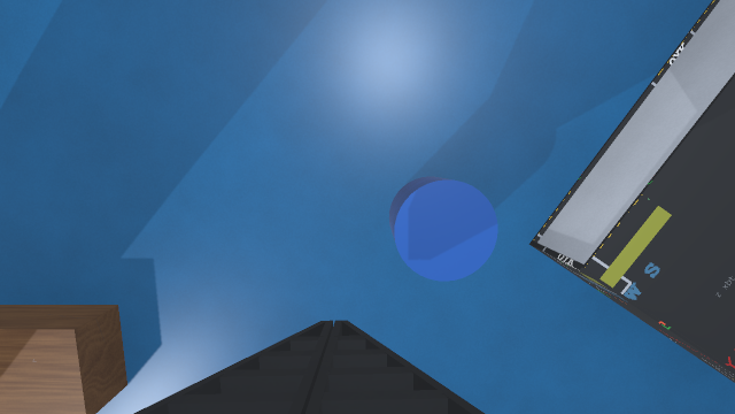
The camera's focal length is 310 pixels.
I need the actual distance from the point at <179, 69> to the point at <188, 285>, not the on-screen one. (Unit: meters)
0.095
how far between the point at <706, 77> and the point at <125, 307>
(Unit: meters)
0.251
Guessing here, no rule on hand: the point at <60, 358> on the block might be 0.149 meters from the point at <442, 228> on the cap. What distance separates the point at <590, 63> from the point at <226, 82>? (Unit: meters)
0.152
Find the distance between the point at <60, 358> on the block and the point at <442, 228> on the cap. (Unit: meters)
0.16
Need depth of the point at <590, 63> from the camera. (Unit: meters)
0.128
